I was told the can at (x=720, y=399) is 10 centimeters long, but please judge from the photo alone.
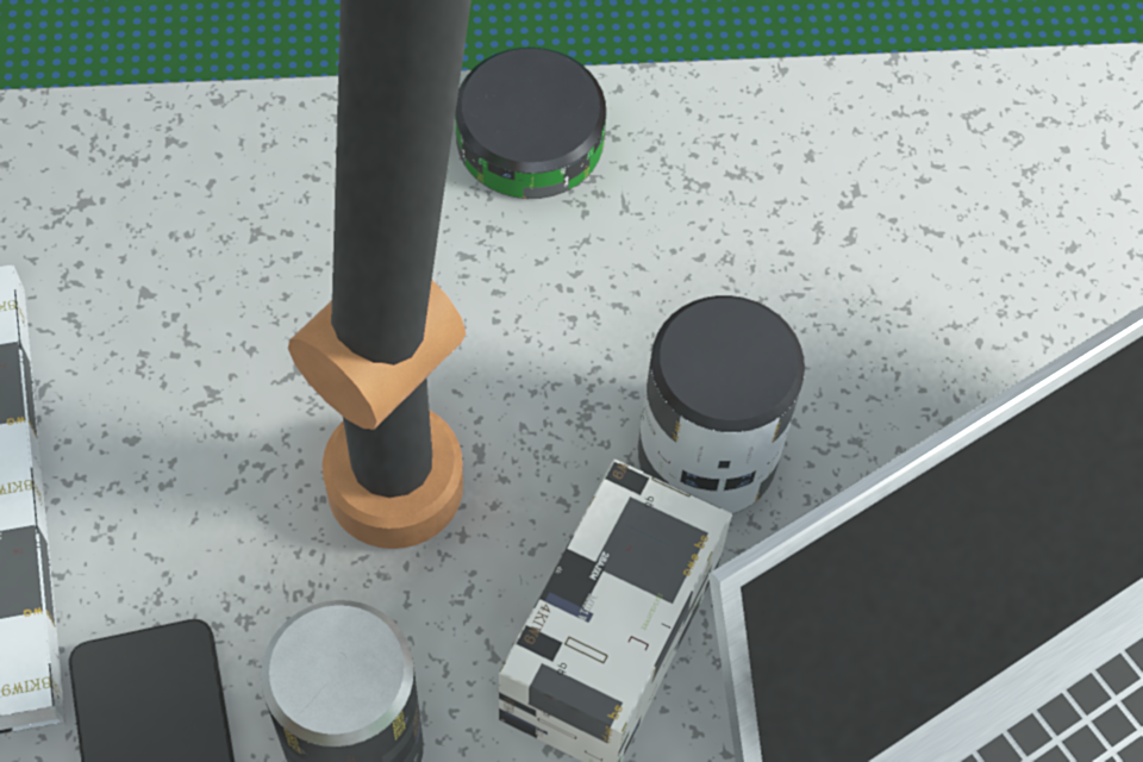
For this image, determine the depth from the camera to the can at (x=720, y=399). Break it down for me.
Real span: about 10.5 cm
Edges: (689, 492), (747, 299)
Span in the image = sqrt((747 - 689)^2 + (492 - 299)^2) = 202 px
Focal length: about 1930 px
Distance = focal length * real span / span in the image = 1930 * 10.5 / 202 = 100.3 cm
